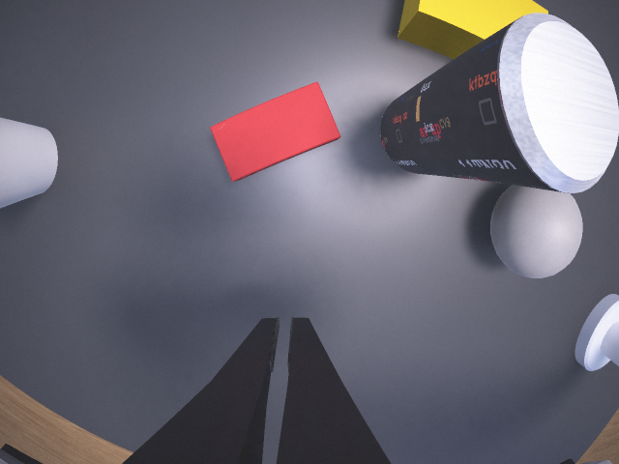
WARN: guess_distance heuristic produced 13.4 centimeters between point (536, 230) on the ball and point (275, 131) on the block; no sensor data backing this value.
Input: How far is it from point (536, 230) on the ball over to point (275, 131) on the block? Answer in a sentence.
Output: Measured in 3D, the distance from point (536, 230) on the ball to point (275, 131) on the block is 15.8 centimeters.
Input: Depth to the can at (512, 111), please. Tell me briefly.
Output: The can at (512, 111) sits 5.9 centimeters from the camera.
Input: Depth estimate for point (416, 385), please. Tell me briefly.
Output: Point (416, 385) has a depth from the camera of 22.8 centimeters.
